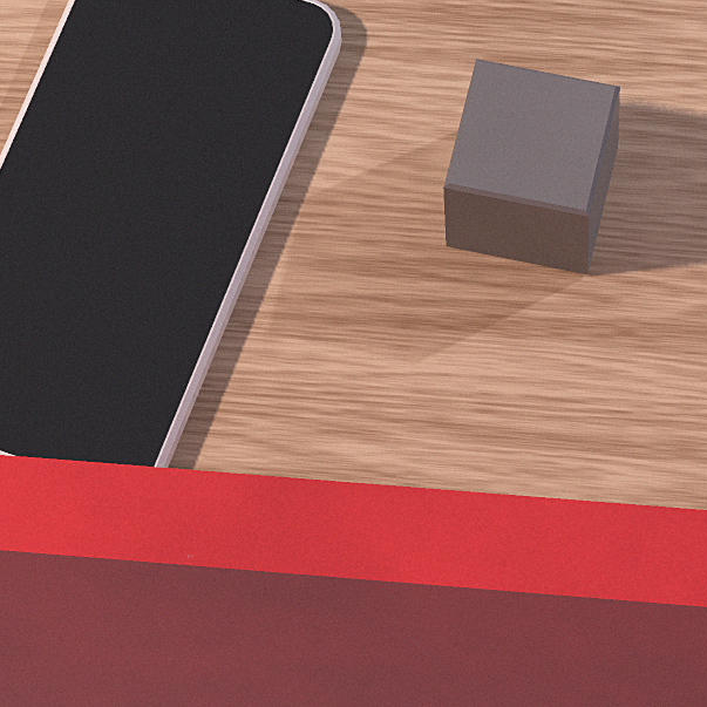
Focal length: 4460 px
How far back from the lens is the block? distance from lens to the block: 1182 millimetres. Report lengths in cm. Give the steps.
Depth: about 118.2 cm (your figure)
Answer: 118.2 cm
